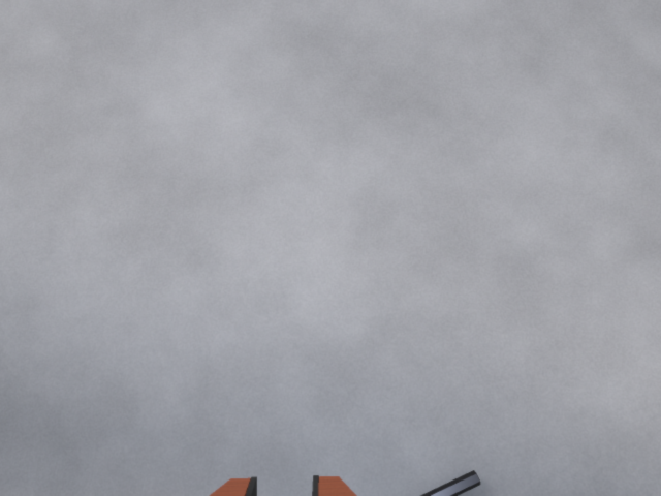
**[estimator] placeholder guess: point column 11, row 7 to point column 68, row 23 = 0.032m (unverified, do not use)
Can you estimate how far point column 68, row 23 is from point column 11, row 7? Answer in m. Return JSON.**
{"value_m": 0.029}

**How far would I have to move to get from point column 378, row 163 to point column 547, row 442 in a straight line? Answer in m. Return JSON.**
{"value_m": 0.122}

